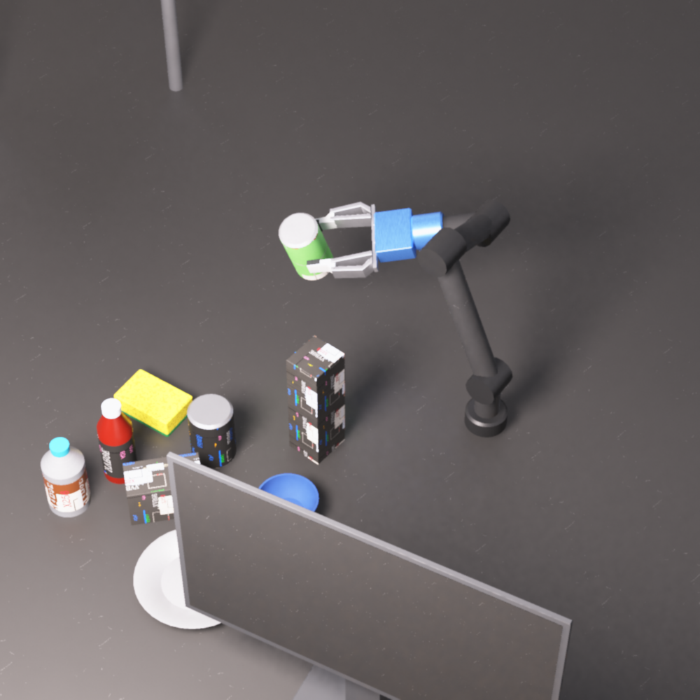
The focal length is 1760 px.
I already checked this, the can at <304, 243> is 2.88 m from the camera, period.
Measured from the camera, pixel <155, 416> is 2.93 m away.
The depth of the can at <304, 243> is 2.88 m.
